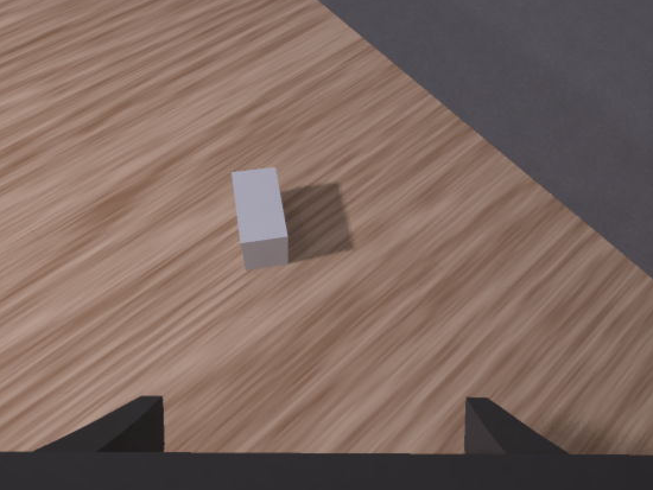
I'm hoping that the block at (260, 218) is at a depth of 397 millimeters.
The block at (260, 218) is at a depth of 290 millimeters.
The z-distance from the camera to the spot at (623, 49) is 1486 millimeters.
